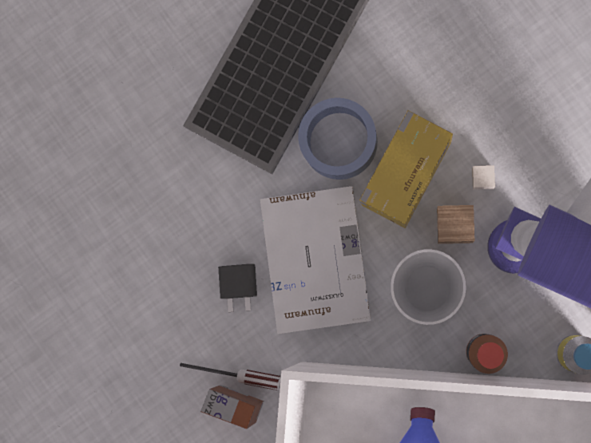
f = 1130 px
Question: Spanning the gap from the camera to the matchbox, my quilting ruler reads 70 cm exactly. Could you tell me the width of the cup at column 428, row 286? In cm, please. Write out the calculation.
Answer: Distance ≈ 134.1 cm
Opposite edges: (402, 260), (455, 313)
Size in pixels = √((455 − 402)² + (313 − 260)²) = 75 px
Physical size = distance × size in pixels ÷ focal length = 134.1 × 75 ÷ 1130 = 8.9 cm
